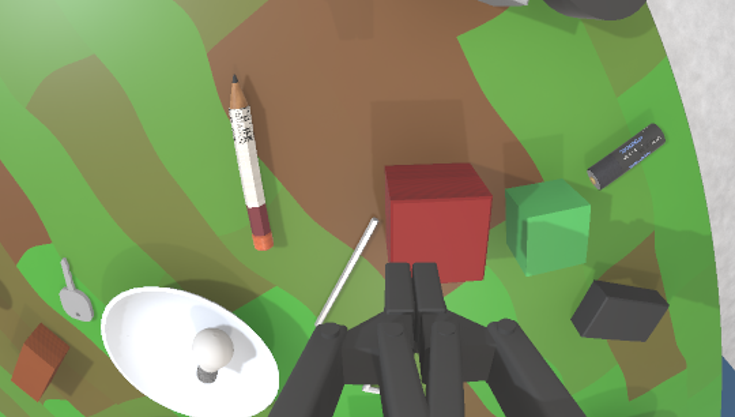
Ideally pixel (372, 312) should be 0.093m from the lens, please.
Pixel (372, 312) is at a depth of 0.256m.
